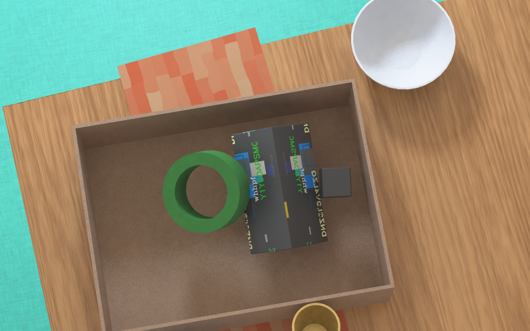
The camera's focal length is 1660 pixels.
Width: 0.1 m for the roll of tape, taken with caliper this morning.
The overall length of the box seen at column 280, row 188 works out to 0.14 m.
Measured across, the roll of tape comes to 0.1 m.
